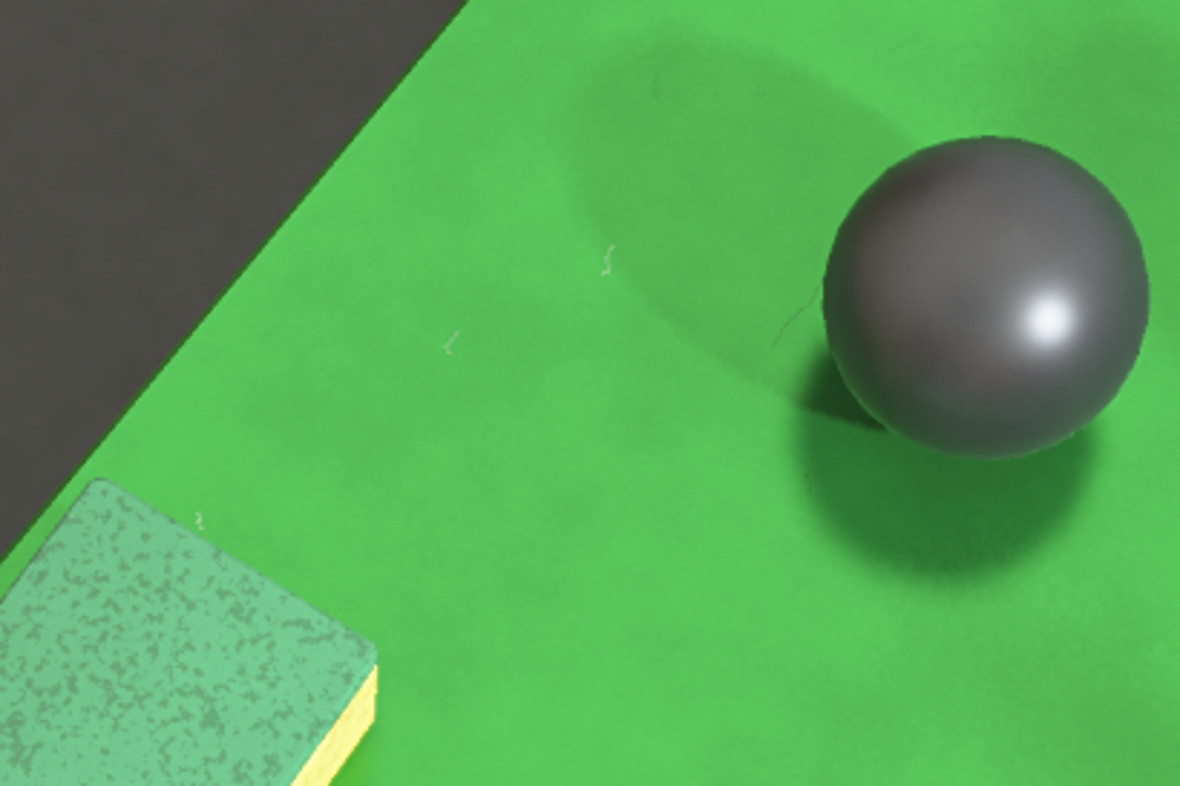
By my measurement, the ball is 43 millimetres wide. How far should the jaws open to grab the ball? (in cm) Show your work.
Physical size = 4.3 cm (from the question)
So the width is 4.3 cm.
